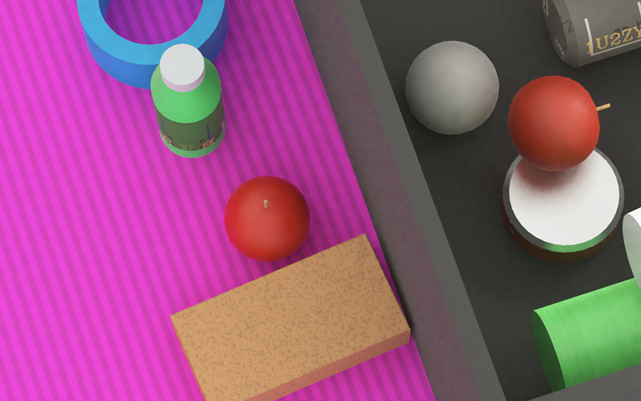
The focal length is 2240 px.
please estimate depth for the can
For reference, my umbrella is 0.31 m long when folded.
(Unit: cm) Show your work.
Real size ≈ 8.6 cm
Edge pixels: (501, 212), (623, 201)
Size in pixels = sqrt((623 - 501)^2 + (212 - 201)^2) = 122 px
Depth = focal length * real size / size in pixels = 2240 * 8.6 / 122 = 157.9 cm
